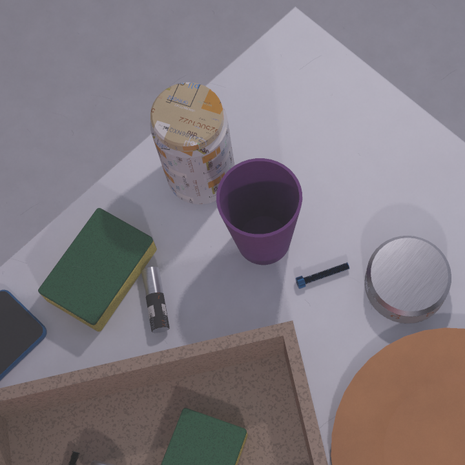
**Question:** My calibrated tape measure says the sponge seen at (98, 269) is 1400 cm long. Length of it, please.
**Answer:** That 1400 cm doesn't fit this picture. I'd estimate 10.8 cm.

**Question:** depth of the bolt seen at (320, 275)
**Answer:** 89.1 cm.

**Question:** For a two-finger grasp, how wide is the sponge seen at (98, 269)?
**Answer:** 7.4 cm.

